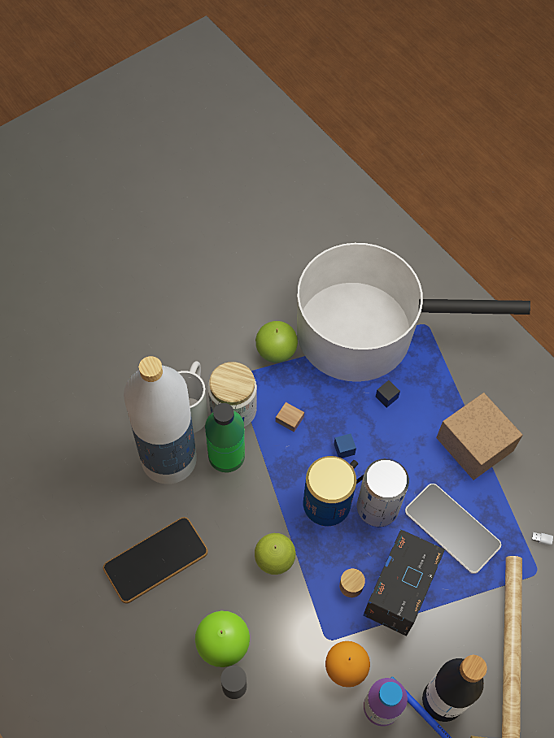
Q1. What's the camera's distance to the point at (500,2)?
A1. 2.98 m

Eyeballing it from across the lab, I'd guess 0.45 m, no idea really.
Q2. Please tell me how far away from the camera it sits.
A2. 2.98 m

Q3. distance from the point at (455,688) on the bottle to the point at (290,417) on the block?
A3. 0.51 m

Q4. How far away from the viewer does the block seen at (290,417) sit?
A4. 1.61 m

